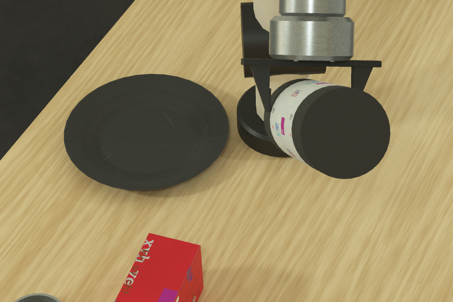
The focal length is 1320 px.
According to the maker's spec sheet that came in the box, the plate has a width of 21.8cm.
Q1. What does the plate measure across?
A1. 21.8cm

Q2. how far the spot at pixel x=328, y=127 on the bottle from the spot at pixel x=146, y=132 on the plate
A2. It comes to 69.8cm.

